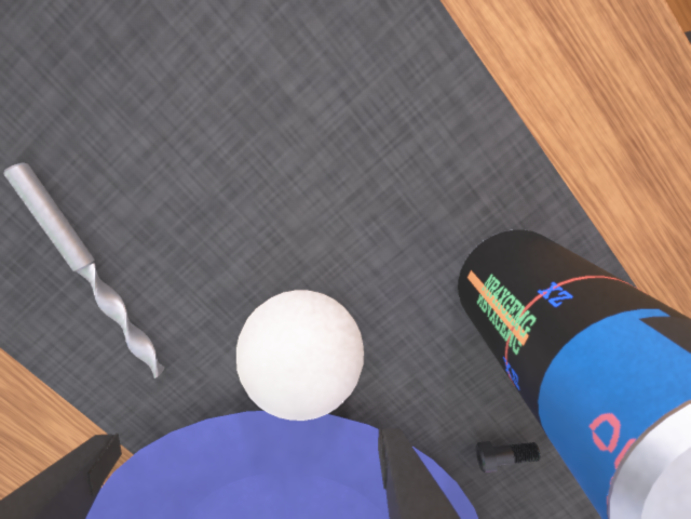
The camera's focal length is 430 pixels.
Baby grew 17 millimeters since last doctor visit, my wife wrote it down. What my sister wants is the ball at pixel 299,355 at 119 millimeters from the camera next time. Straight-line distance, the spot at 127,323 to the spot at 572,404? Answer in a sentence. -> It's about 193 millimeters.
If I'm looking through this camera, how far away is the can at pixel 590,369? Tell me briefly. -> Approximately 109 millimeters.
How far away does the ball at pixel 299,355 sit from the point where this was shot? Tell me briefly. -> Estimated at 168 millimeters.
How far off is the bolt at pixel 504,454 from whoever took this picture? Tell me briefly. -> About 236 millimeters from the camera.
